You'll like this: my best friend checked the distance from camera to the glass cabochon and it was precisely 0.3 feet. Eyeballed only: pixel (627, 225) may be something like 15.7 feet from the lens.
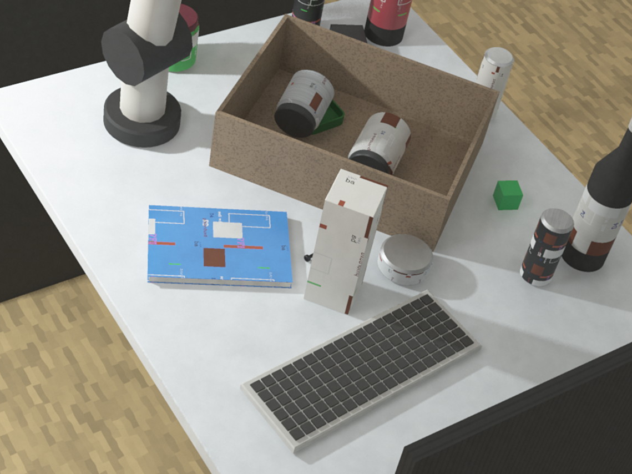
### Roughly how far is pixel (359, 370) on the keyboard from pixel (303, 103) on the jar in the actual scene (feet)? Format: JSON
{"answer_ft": 1.7}

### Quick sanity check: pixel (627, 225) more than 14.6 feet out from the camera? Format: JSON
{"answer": false}

